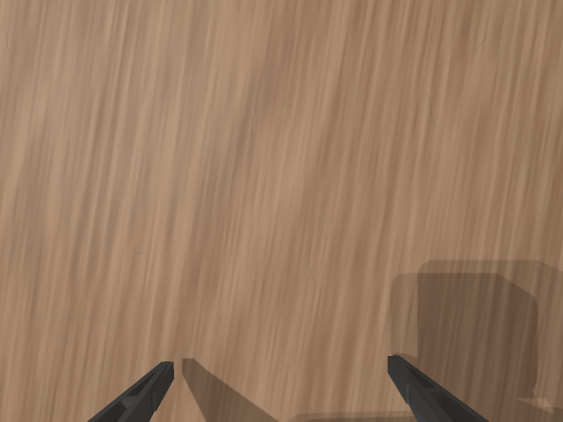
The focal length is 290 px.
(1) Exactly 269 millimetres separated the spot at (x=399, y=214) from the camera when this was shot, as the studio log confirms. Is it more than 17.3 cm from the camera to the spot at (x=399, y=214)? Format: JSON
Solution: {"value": true}
